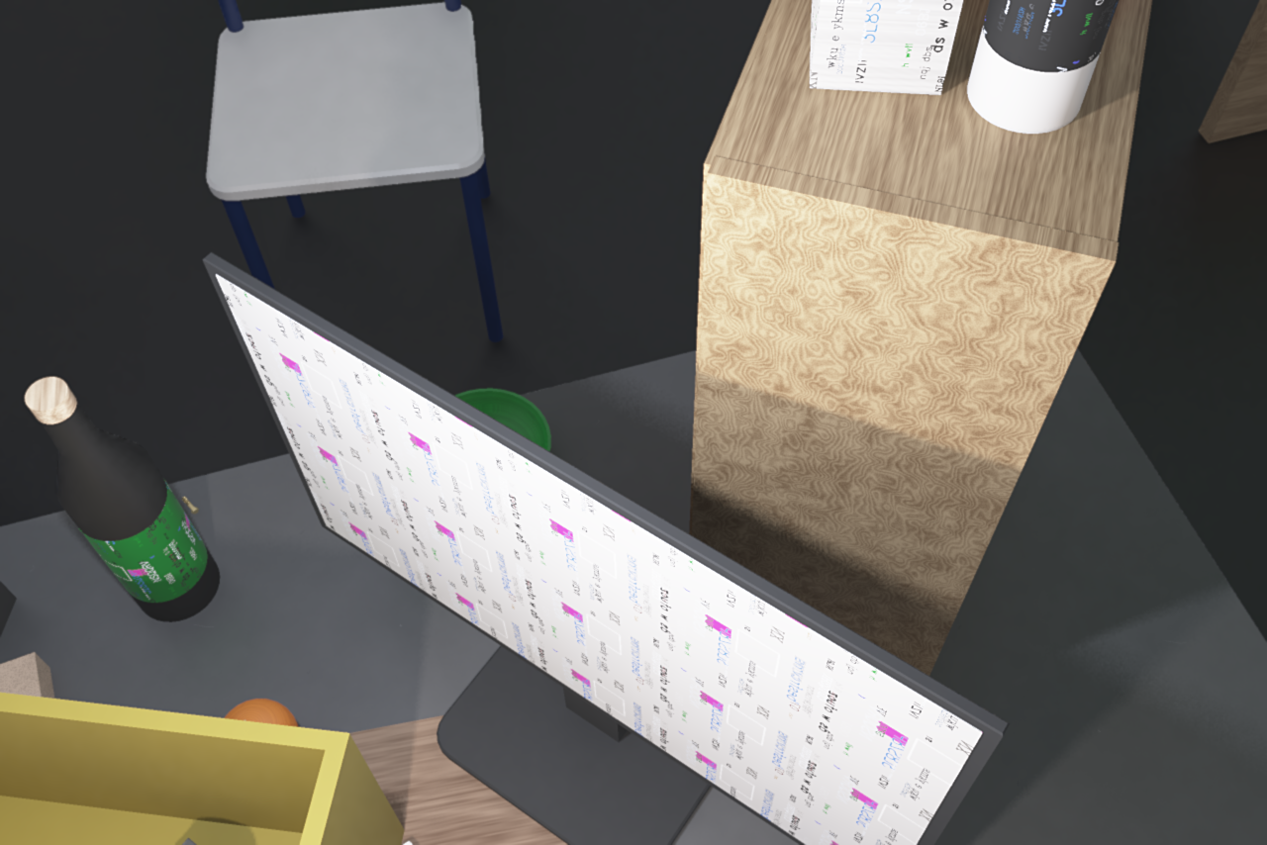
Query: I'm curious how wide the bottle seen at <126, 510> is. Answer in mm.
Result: 76mm
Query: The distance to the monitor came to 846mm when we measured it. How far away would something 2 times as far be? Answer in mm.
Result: 1692mm
